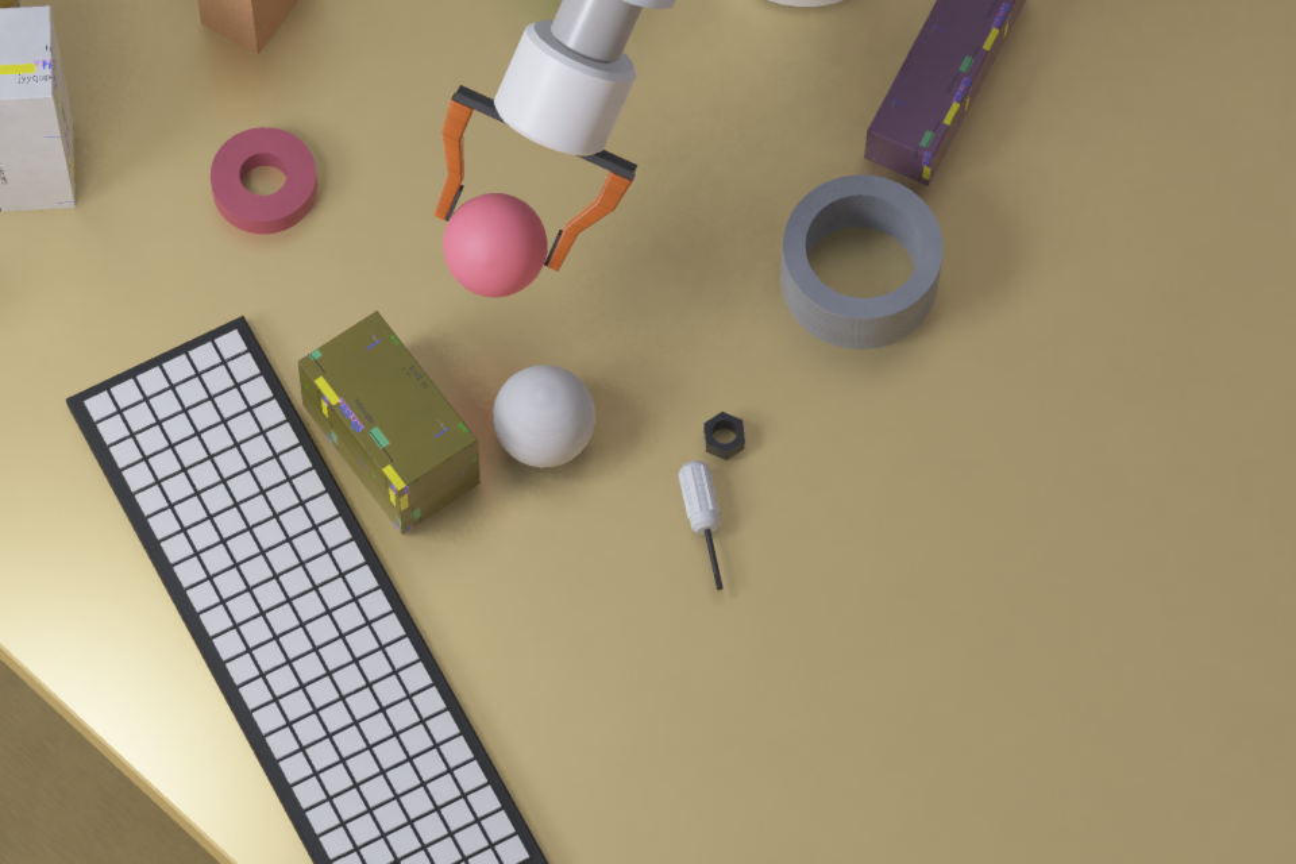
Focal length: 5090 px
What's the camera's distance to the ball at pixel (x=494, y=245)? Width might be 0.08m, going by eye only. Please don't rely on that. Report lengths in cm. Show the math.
Actual size ≈ 6.6 cm
Endpoints: (448, 222), (541, 268)
Apparent size = √((541 - 448)² + (268 - 222)²) = 104 px
Distance from the camera = focal length × actual size / apparent size = 5090 × 6.6 / 104 = 323.0 cm
